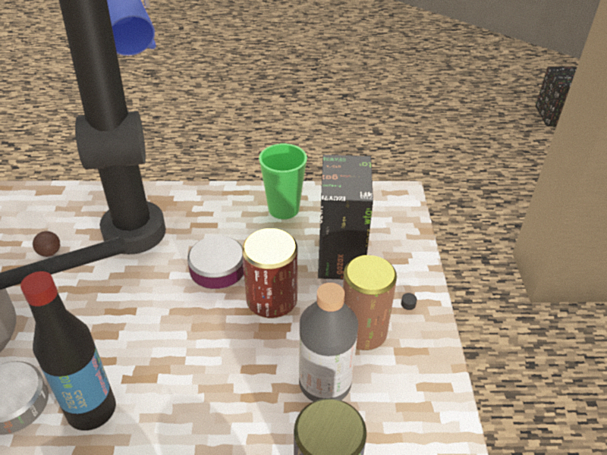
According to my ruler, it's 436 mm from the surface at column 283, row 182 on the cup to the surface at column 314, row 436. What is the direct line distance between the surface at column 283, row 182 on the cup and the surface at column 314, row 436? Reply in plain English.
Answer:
436 mm
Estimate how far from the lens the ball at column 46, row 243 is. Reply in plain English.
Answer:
The depth is 909 mm.
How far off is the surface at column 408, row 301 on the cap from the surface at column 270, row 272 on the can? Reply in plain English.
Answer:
Straight line: 212 mm.
